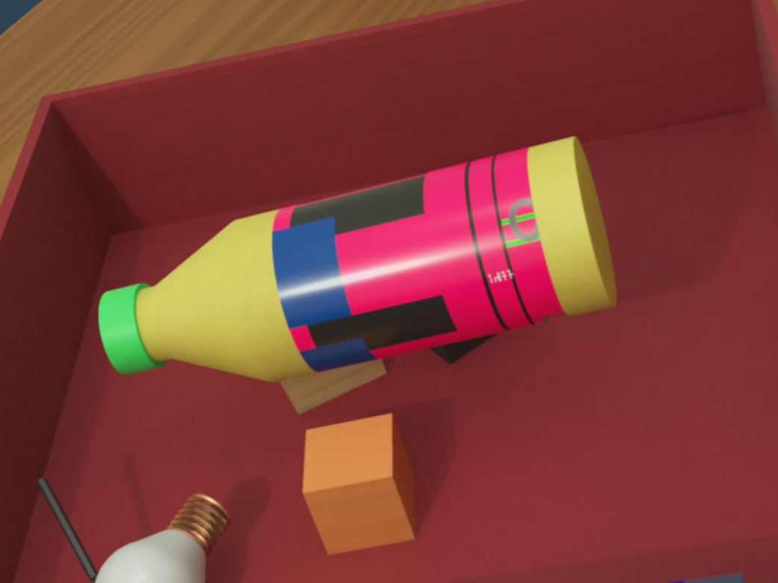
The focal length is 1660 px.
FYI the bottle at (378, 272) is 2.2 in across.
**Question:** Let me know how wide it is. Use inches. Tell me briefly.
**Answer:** 2.2 in

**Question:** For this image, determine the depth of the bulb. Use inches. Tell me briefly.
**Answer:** Depth: 21 in.

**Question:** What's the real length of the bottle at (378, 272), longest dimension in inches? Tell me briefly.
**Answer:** 6.9 in.

